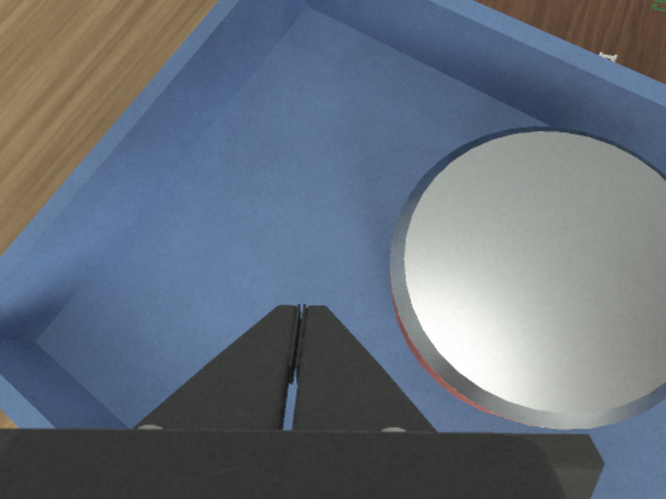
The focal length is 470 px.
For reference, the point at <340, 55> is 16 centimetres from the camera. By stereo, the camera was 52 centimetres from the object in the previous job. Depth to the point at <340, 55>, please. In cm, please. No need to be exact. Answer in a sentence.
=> The camera sees the point at <340, 55> at a depth of 16 centimetres.
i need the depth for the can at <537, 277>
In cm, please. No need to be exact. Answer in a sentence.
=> Along the camera's viewing axis, the can at <537, 277> is 10 centimetres out.
